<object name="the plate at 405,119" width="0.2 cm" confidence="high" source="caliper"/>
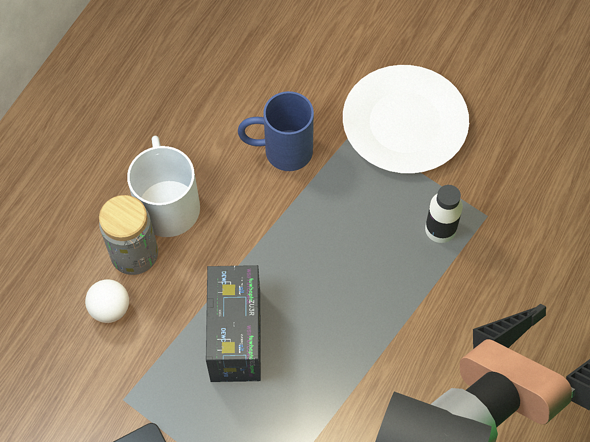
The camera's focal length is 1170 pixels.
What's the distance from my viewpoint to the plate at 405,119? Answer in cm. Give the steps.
0.2 cm can't be right, so I'll go by the picture.
Physical size: about 17.9 cm
Edges: (342, 119), (468, 119)
Size in pixels = 468 - 342 = 126 px
Distance = focal length * physical size / size in pixels = 1170 * 17.9 / 126 = 166.2 cm
